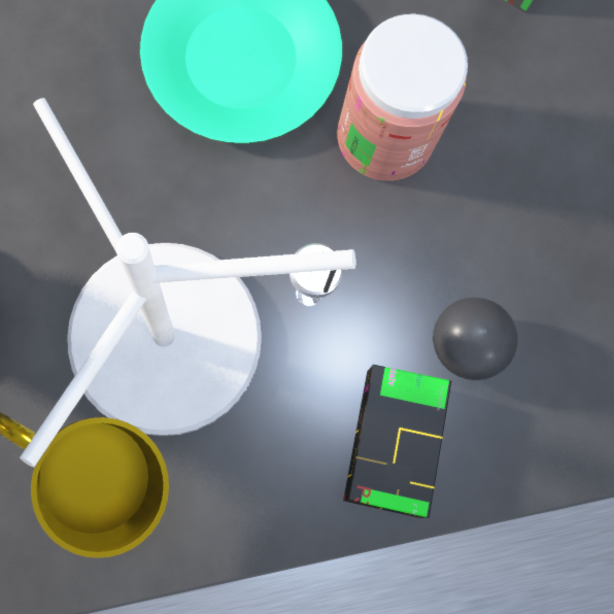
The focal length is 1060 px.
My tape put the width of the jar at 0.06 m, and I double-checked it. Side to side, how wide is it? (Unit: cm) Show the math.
Actual size = 6.0 cm (your figure)
No estimate is needed, so the answer is 6.0 cm.
